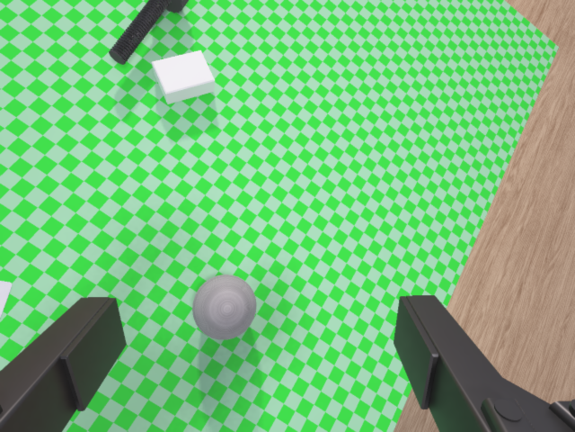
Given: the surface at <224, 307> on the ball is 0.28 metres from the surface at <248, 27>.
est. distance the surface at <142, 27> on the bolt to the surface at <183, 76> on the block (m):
0.05
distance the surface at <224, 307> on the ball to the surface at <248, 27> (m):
0.28
